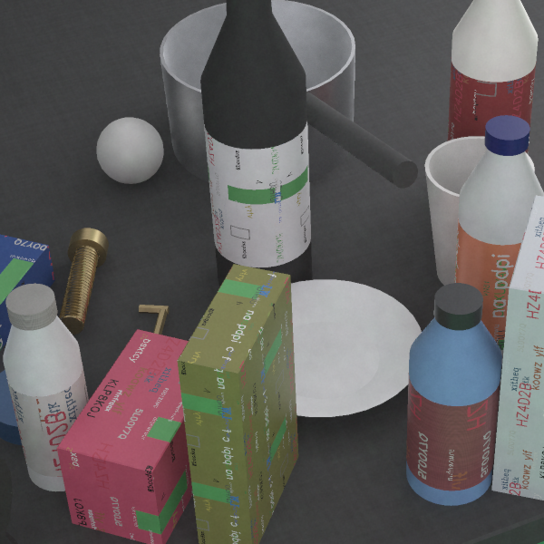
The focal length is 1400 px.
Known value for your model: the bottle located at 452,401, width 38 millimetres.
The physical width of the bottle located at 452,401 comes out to 38 millimetres.
